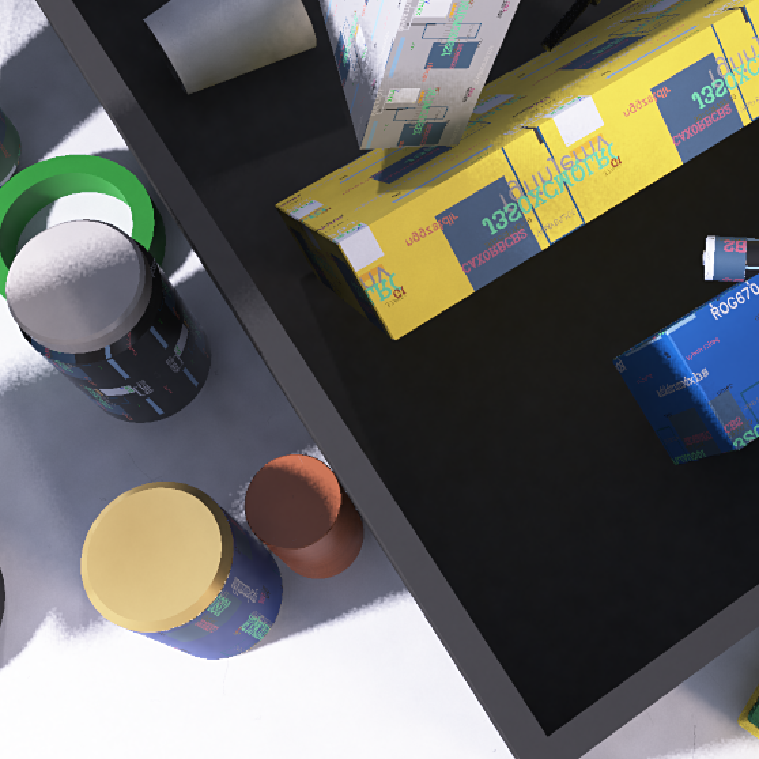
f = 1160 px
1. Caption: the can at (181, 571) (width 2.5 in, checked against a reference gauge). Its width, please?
2.5 in
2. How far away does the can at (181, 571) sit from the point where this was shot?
20 in
